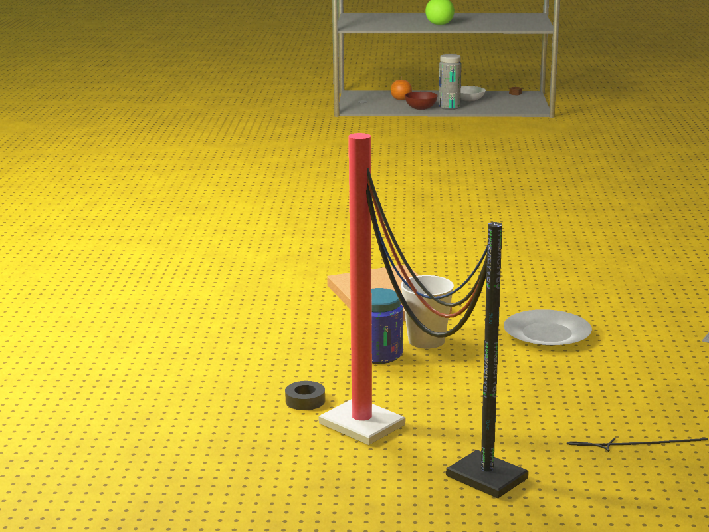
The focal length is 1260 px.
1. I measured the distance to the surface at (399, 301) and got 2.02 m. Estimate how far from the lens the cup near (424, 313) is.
2.06 m.
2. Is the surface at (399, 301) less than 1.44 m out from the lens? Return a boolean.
False
